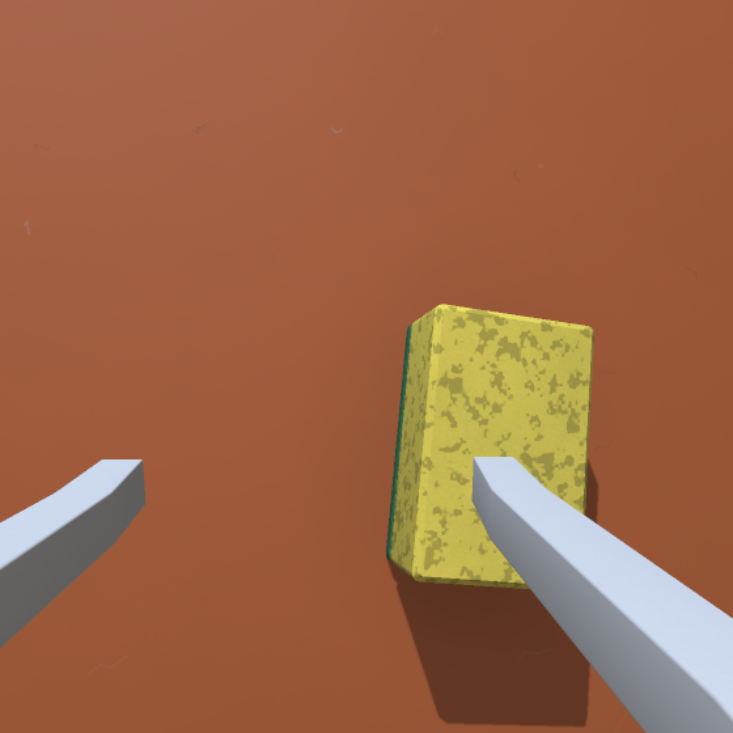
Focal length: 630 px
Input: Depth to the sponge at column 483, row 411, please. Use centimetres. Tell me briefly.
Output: 19.8 cm, roughly.
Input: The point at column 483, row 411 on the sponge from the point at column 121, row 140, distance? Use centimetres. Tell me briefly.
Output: It's about 15.6 cm.
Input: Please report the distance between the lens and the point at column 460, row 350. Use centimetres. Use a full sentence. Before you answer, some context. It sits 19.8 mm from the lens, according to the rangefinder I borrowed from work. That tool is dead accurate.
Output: About 19.8 cm, going by the photo. Is 19.8 mm a typo?
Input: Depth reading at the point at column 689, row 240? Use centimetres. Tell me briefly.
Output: Estimated at 26.4 cm.
